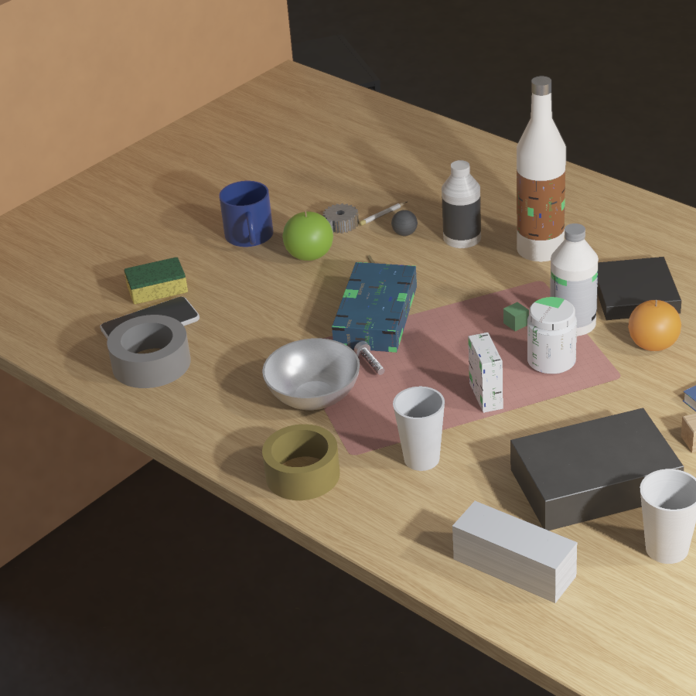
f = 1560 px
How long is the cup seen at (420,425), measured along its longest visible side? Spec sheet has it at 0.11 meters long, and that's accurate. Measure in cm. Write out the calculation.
Real size ≈ 11.0 cm, as given
No estimate is needed, so the answer is 11.0 cm.
